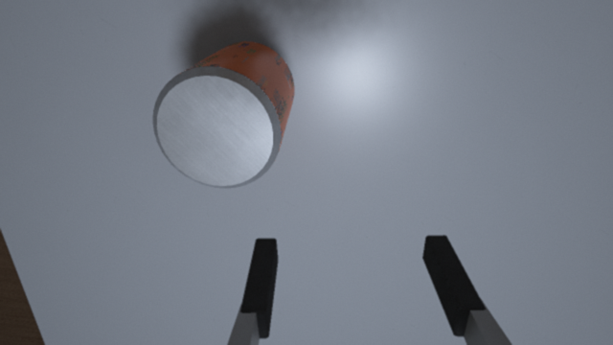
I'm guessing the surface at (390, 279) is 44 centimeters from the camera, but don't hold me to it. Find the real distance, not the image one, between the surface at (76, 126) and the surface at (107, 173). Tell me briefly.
Looks like 5.1 centimeters.

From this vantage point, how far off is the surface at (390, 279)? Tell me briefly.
Maybe 38.9 centimeters.

